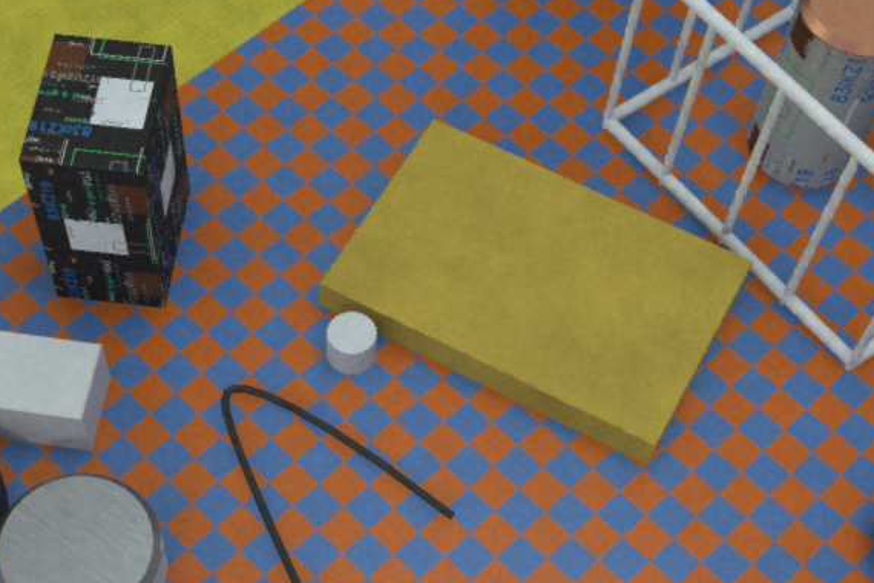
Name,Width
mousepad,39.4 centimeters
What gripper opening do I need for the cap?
Approximately 2.6 centimeters.
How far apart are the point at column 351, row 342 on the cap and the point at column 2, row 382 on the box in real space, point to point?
I get 18.8 centimeters.
